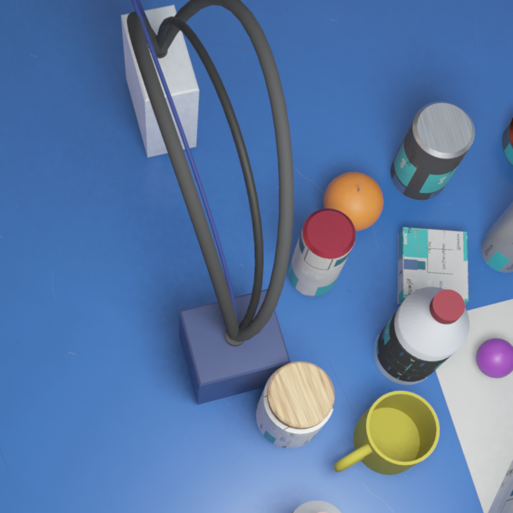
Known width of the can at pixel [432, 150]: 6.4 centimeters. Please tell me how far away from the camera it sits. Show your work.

Actual size = 6.4 cm (as stated)
Opposite edges: (406, 134), (457, 167)
Size in pixels = √((457 − 406)² + (167 − 134)²) = 61 px
Focal length ≈ 1020 px
Depth = focal length × actual size ÷ size in pixels = 1020 × 6.4 ÷ 61 = 107.0 cm
